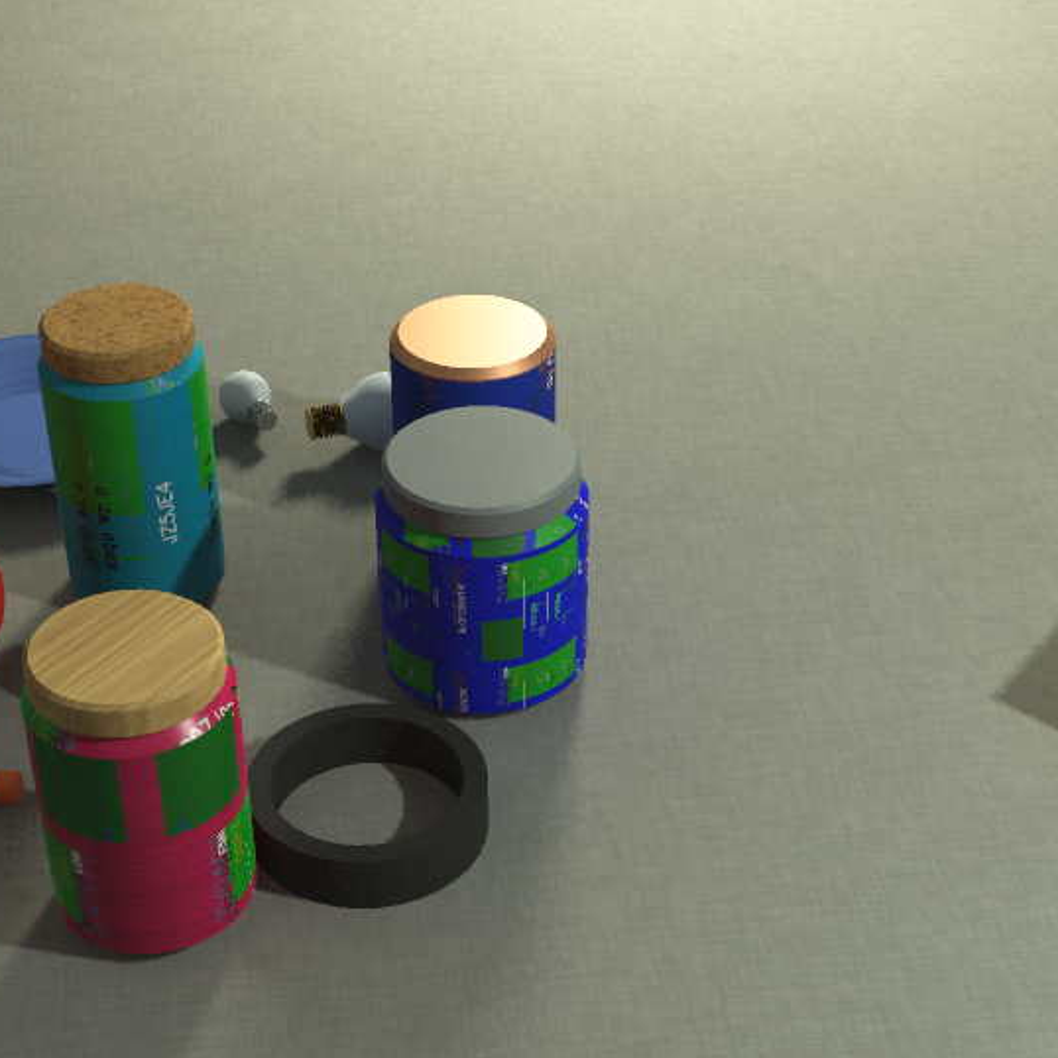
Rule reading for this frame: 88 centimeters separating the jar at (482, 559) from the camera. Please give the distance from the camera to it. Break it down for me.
Depth = 88.0 cm (your figure)
No estimate is needed, so the answer is 88.0 cm.
